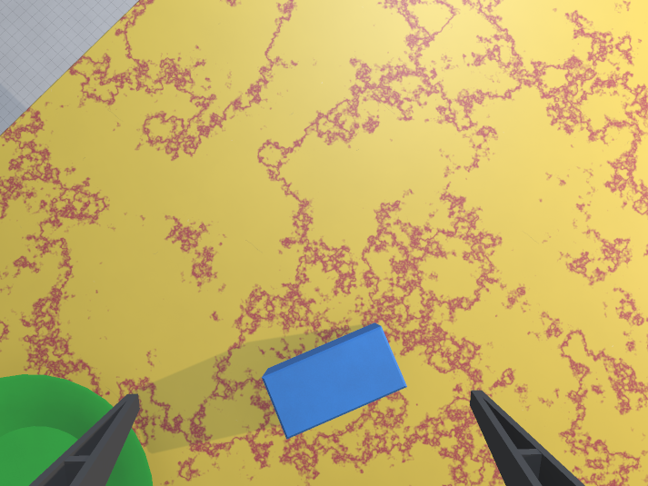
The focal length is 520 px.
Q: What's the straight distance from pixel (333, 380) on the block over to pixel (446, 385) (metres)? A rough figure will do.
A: about 0.1 m
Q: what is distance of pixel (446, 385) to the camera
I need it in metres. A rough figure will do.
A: about 0.39 m
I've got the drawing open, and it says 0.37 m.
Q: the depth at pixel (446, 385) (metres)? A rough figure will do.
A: 0.37 m
